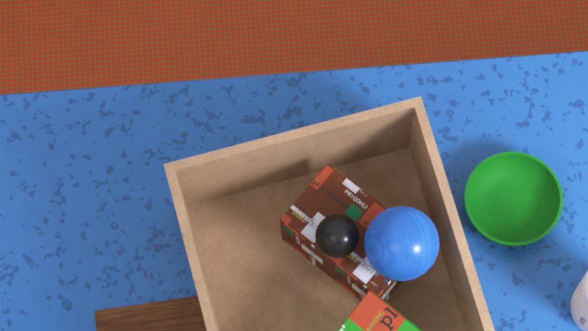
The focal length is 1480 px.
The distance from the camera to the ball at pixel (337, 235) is 1.41 metres.
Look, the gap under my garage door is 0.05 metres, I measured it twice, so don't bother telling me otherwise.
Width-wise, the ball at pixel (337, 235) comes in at 0.04 metres.
